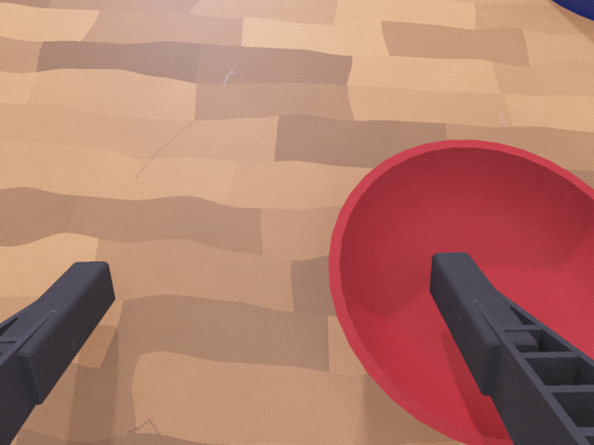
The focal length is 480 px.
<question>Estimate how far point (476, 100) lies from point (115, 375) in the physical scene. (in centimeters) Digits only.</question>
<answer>15.5</answer>
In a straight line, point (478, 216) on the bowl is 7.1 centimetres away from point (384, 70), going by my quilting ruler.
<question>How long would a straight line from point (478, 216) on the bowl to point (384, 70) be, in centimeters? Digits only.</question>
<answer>7.1</answer>
